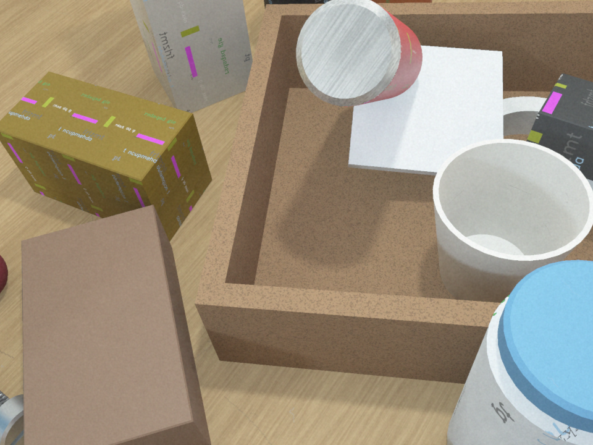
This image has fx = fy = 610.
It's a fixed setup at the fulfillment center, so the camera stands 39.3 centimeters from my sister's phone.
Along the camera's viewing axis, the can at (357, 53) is 29.9 centimeters out.
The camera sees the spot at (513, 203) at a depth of 38.5 centimeters.
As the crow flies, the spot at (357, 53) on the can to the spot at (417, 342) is 15.2 centimeters.
